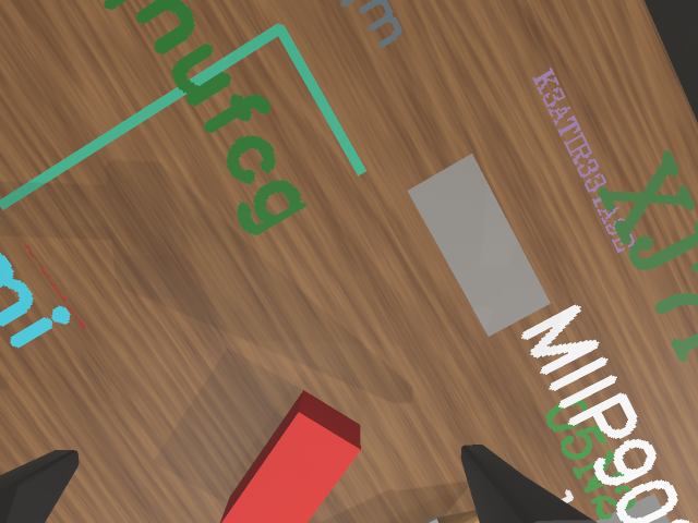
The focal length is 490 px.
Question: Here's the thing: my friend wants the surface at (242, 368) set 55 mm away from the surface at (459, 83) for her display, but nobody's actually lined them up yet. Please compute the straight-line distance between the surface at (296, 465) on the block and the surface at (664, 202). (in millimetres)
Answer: 128 mm

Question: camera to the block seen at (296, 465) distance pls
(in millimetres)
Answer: 140 mm

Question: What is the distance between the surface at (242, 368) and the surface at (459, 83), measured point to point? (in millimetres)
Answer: 103 mm

